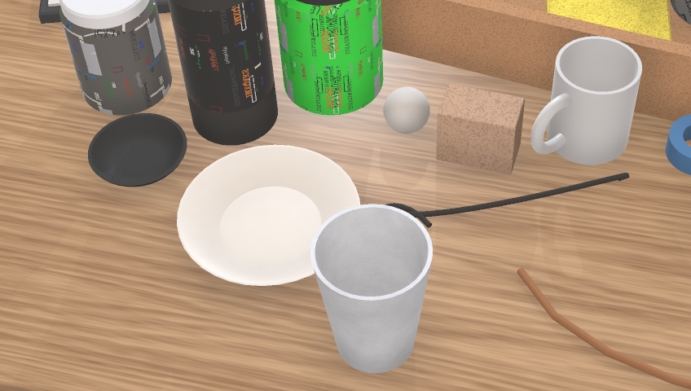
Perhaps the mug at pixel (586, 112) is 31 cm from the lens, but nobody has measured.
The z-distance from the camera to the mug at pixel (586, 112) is 94 cm.
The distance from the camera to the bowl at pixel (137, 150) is 101 cm.
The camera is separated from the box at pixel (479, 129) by 95 cm.
